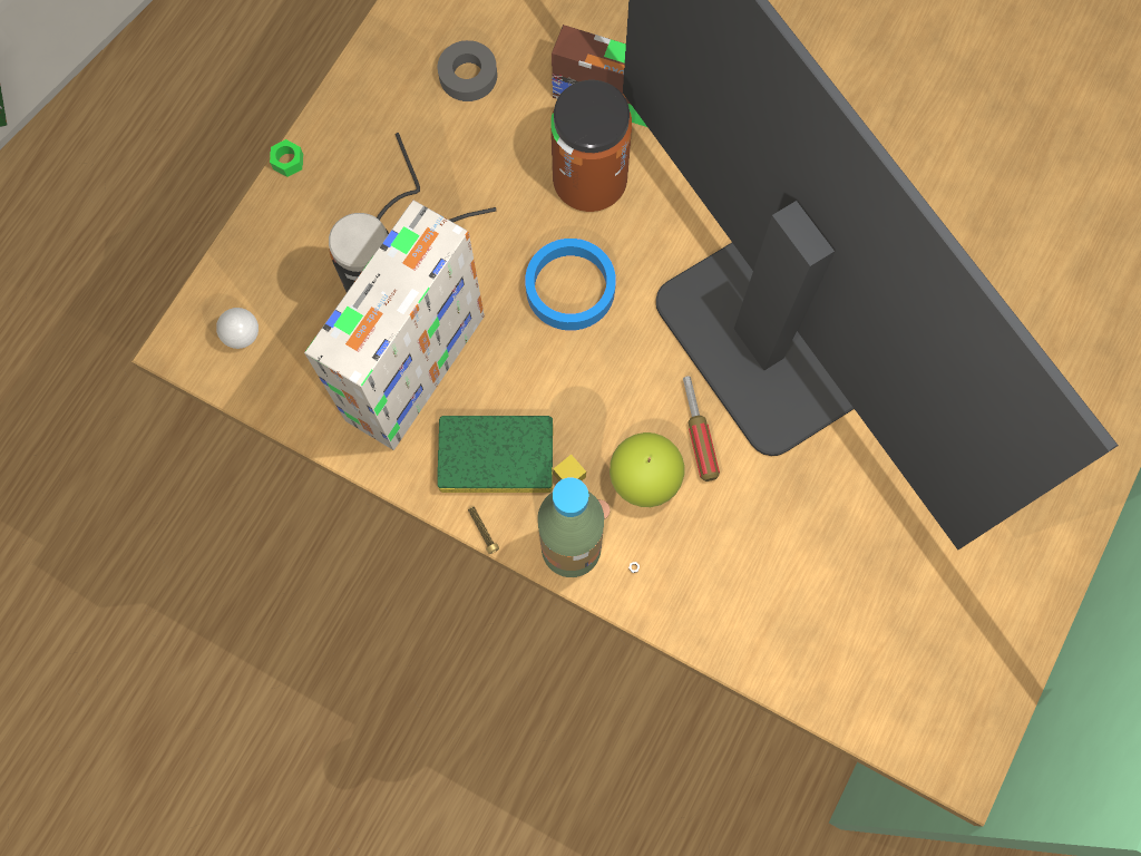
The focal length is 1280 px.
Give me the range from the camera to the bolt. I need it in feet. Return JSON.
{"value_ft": 4.2}
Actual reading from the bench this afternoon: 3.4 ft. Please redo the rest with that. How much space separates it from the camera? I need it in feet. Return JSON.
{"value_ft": 3.4}
